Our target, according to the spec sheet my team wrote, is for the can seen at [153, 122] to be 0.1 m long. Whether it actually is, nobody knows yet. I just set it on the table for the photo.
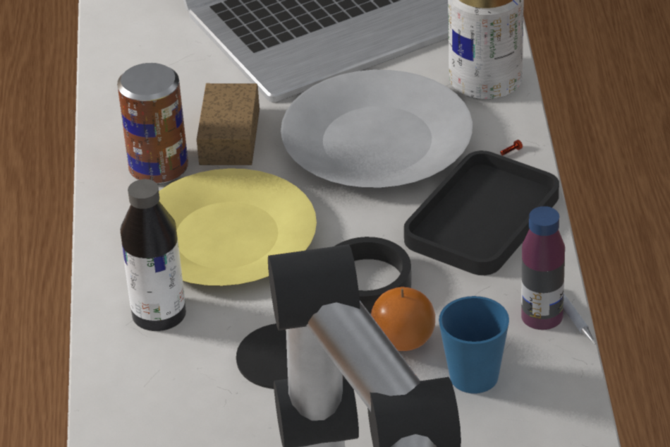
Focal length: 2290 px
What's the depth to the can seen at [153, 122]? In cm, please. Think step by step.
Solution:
Real span ~ 13.3 cm
Edge pixels: (145, 63), (161, 183)
Apparent span = sqrt((161 - 145)**2 + (183 - 63)**2) = 121 px
Depth = focal length * real span / apparent span = 2290 * 13.3 / 121 = 251.7 cm
